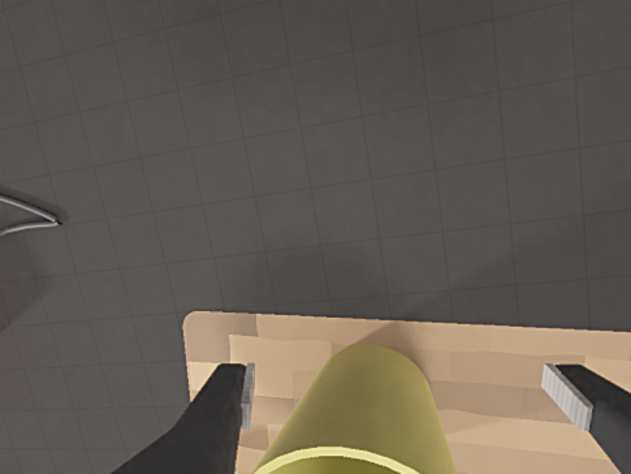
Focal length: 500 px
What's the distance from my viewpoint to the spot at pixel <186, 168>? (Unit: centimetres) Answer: 24.8 centimetres
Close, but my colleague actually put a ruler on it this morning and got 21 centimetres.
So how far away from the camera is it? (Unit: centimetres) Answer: 21 centimetres
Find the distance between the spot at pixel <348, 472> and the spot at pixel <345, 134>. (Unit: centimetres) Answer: 13.7 centimetres
